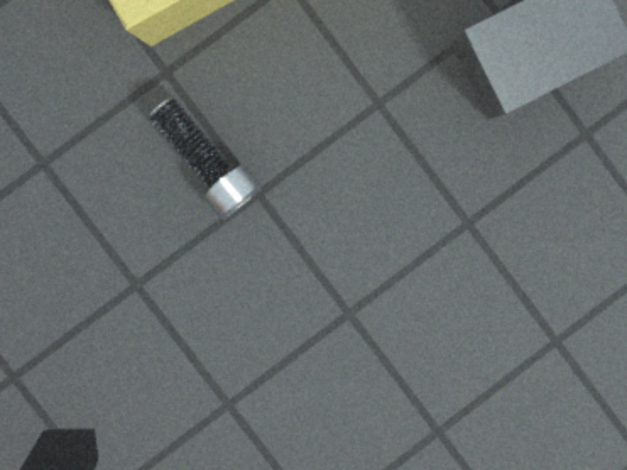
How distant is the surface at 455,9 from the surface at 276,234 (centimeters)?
Approx. 8.7 cm
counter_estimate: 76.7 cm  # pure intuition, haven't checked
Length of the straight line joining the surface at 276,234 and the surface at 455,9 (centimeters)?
Approx. 8.7 cm
